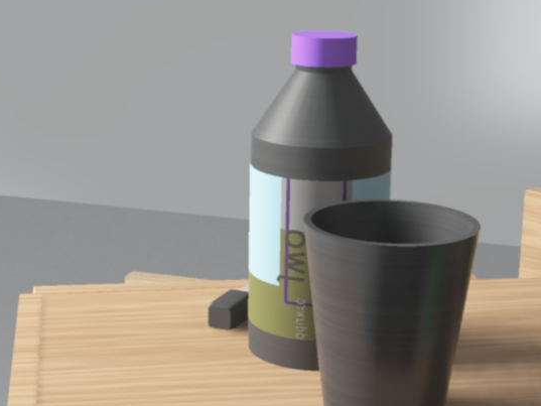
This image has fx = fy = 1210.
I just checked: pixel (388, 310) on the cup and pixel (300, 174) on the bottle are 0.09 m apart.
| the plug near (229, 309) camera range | 0.589 m |
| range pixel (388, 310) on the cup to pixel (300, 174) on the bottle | 0.09 m |
